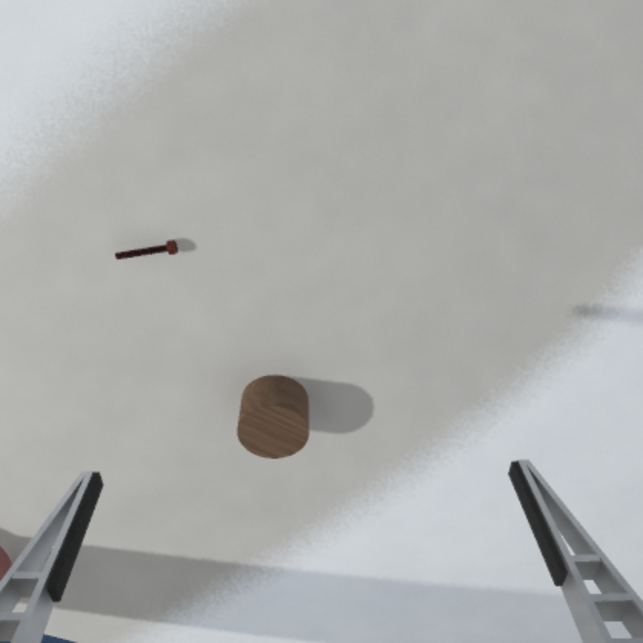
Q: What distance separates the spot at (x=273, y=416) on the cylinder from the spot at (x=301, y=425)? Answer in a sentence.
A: Between the spot at (x=273, y=416) on the cylinder and the spot at (x=301, y=425), the distance is 13 mm.
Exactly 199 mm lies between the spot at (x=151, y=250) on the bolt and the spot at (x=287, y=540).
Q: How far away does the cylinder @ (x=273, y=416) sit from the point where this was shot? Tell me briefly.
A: The depth of the cylinder @ (x=273, y=416) is 247 mm.
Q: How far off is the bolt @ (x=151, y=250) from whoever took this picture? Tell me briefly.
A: The bolt @ (x=151, y=250) sits 222 mm from the camera.
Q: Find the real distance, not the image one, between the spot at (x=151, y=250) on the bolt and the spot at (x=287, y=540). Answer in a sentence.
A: Between the spot at (x=151, y=250) on the bolt and the spot at (x=287, y=540), the distance is 199 mm.
